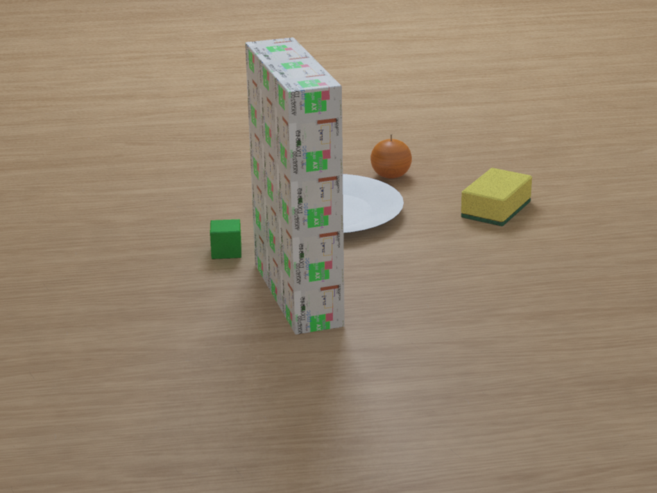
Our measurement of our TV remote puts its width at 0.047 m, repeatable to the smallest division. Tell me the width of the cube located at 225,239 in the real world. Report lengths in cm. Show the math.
Distance from the camera ≈ 164.5 cm
Opposite edges: (210, 239), (240, 238)
Apparent size = √((240 − 210)² + (239 − 238)²) = 30 px
Focal length ≈ 1270 px
Real size = distance from the camera × apparent size / focal length = 164.5 × 30 / 1270 = 3.9 cm
